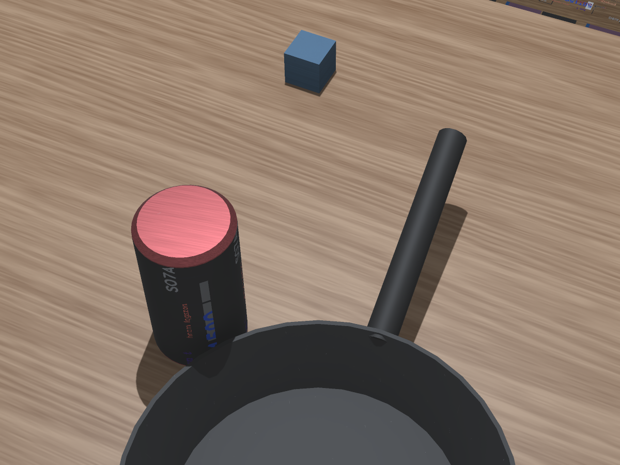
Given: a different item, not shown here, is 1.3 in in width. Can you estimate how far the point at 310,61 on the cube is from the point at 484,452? 14.6 in.
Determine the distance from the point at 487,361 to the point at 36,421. 12.1 in.
